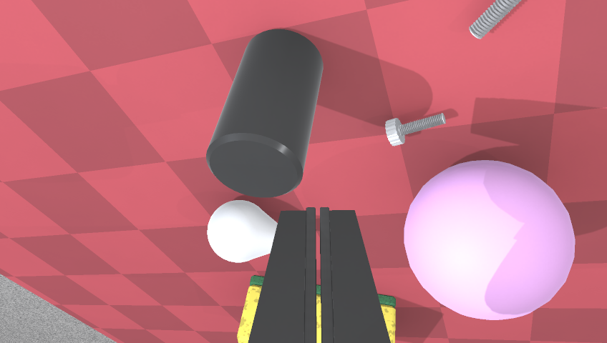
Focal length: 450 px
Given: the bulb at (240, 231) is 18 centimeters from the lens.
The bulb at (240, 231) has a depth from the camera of 18 centimeters.
